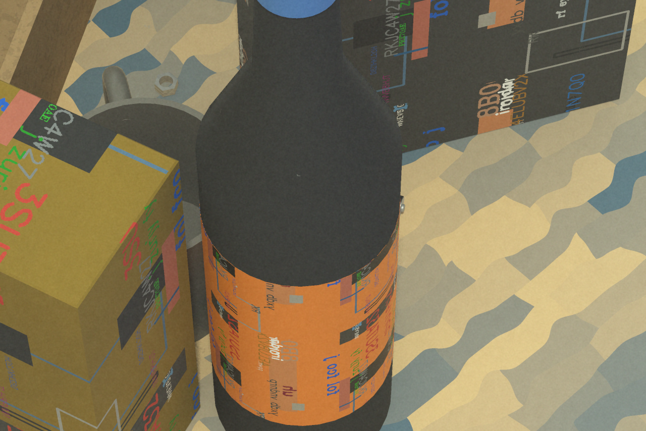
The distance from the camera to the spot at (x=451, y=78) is 110.6 centimetres.
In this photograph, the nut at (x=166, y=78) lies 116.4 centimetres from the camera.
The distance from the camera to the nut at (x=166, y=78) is 116.4 centimetres.
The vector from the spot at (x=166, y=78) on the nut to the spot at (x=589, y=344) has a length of 23.4 centimetres.
